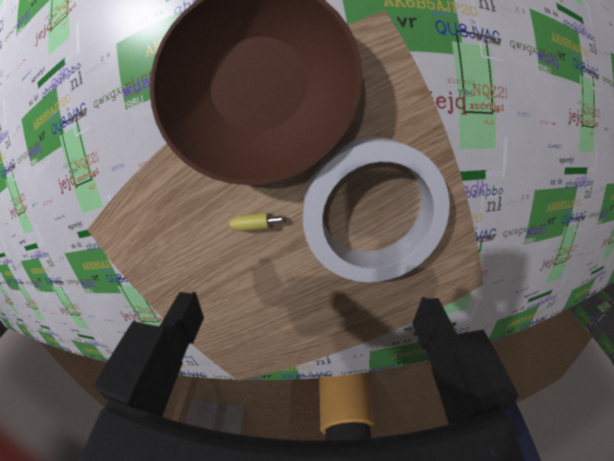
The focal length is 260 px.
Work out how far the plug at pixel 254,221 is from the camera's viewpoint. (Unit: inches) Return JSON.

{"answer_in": 6.9}

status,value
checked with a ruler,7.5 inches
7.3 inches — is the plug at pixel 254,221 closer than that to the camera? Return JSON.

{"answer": false}

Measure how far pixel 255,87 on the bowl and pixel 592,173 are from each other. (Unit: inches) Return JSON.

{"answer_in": 15.3}

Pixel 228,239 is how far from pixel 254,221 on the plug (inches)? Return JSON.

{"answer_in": 1.5}

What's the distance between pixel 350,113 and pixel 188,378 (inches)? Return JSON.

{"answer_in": 79.1}

